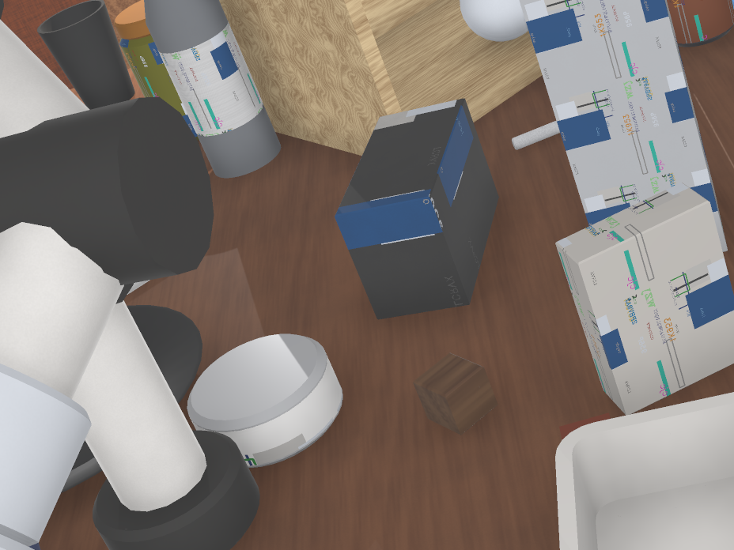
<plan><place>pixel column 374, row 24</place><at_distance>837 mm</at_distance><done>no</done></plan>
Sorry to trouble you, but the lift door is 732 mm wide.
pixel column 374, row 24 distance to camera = 1210 mm
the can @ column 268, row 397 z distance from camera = 735 mm
